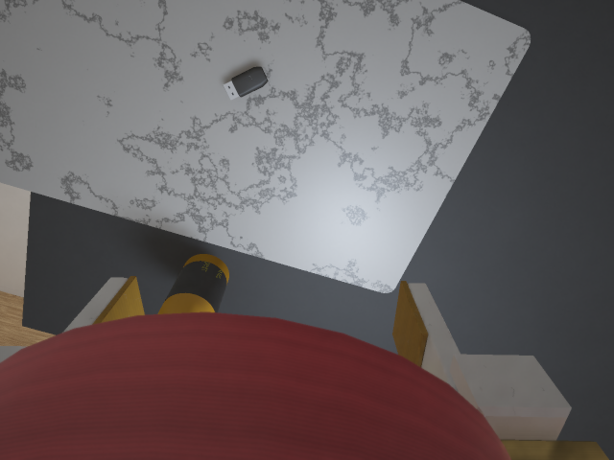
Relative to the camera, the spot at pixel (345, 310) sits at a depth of 44.9 cm.
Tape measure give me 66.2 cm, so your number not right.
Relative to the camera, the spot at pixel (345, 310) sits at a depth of 66.2 cm.
